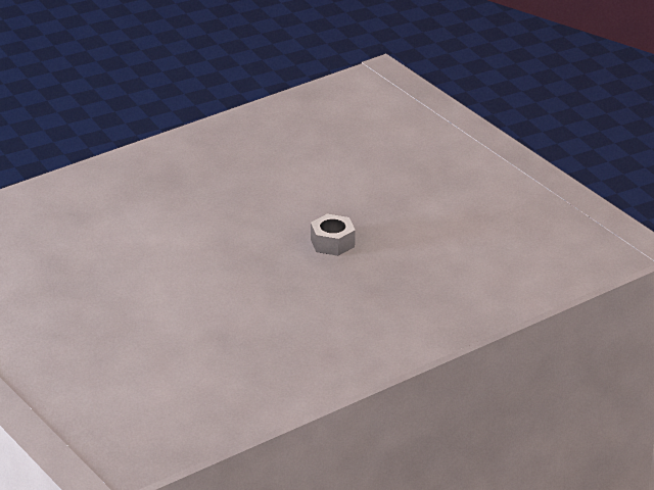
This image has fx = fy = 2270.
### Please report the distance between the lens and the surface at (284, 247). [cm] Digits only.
109.2

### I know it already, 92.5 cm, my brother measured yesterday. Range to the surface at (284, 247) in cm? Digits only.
92.5

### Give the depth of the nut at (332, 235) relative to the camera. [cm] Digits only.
91.7

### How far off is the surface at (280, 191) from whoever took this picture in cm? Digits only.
96

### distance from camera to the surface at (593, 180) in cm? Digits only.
299.7

